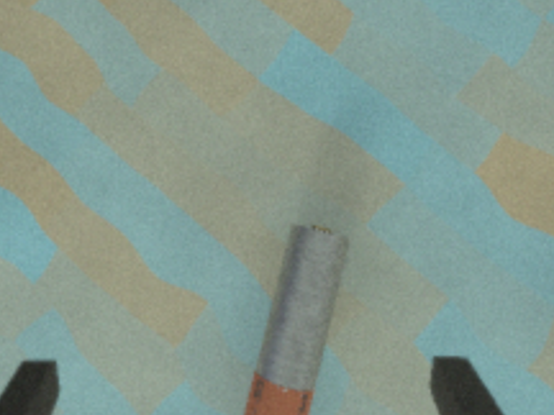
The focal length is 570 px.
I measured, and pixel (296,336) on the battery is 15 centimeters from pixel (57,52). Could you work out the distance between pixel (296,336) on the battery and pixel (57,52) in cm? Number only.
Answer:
15
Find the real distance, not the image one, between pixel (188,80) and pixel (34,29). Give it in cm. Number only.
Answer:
7.3
